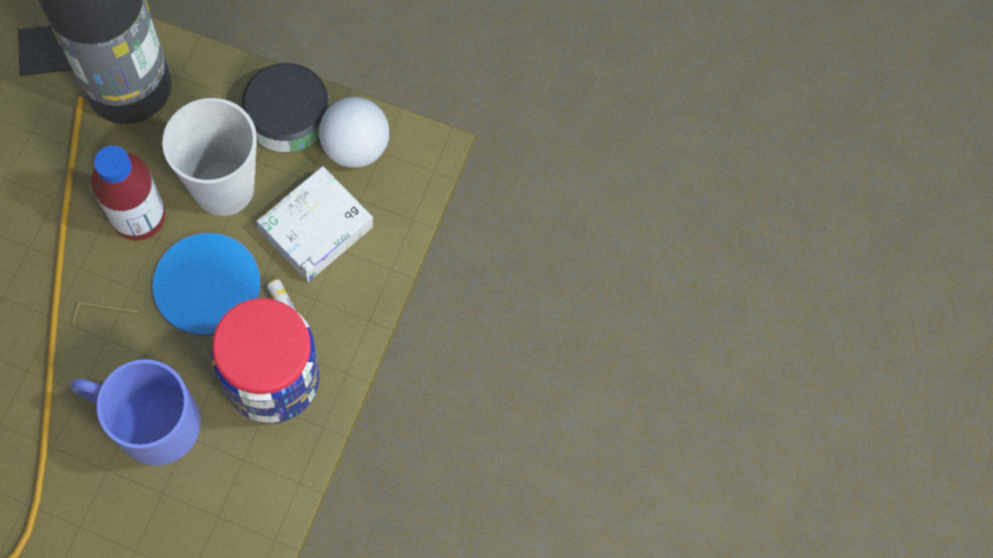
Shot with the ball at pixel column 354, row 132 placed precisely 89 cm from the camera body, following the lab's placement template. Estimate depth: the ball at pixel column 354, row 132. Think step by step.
Depth = 89.0 cm (given)
Answer: 89.0 cm
